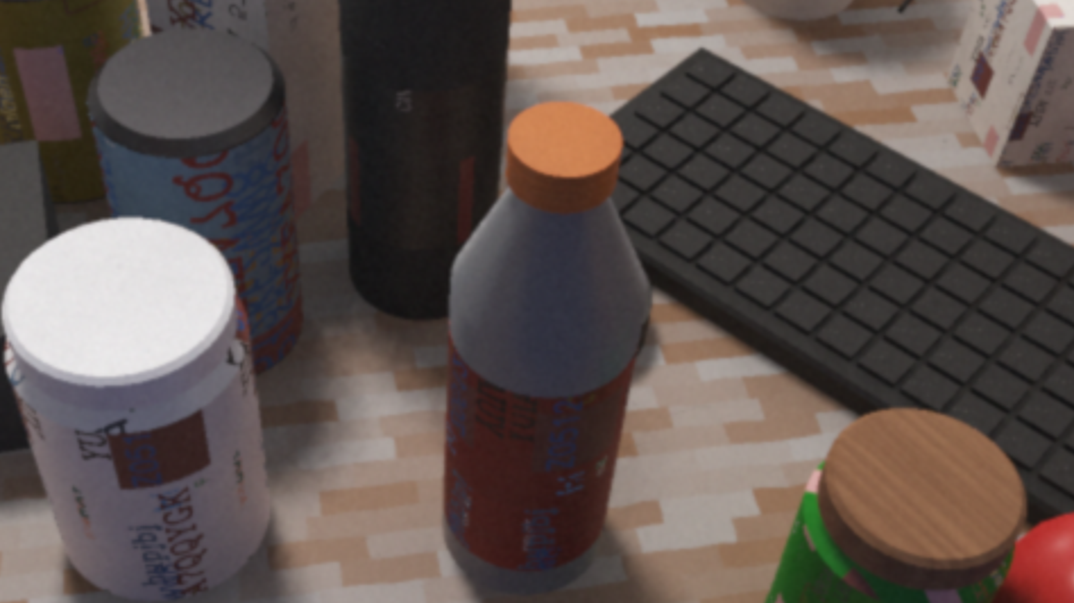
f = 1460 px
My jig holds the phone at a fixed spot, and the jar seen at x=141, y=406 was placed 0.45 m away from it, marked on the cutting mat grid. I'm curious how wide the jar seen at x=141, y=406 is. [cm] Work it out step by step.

Distance from the camera = 45.0 cm (from the question)
Edge pixels: (33, 444), (253, 374)
Apparent size = sqrt((253 - 33)**2 + (444 - 374)**2) = 231 px
Real size = distance from the camera * apparent size / focal length = 45.0 * 231 / 1460 = 7.1 cm
